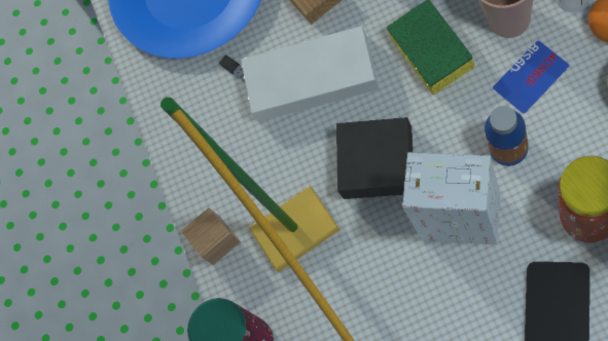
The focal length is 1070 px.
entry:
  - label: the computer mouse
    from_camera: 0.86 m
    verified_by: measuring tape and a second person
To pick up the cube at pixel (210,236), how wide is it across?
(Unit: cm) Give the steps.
Distance from the camera ≈ 128.4 cm
Opposite edges: (195, 249), (225, 223)
Size in pixels = √((225 - 195)² + (249 - 223)²) = 40 px
Real size = distance from the camera × size in pixels / focal length = 128.4 × 40 / 1070 = 4.8 cm
